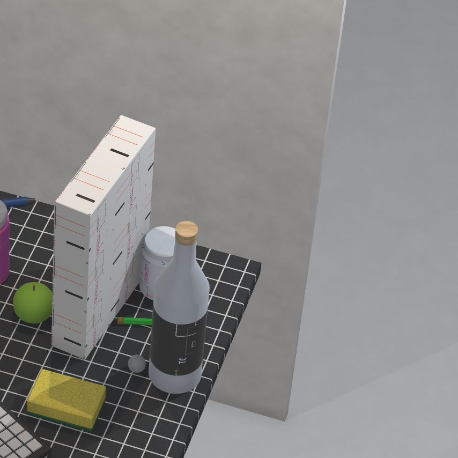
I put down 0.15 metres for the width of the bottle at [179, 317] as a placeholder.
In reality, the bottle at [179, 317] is 0.07 metres wide.
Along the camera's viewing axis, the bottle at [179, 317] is 3.08 metres out.
